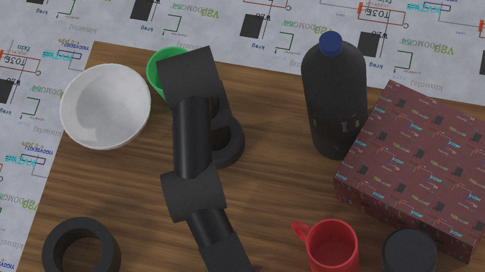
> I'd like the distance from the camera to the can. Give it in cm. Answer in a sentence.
The distance between the lens and the can is 137cm.
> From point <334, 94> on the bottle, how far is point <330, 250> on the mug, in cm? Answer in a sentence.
The Euclidean distance from point <334, 94> on the bottle to point <330, 250> on the mug measures 28cm.
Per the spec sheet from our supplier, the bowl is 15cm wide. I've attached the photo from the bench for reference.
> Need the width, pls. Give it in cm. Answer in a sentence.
For the bowl, the width is 15cm.
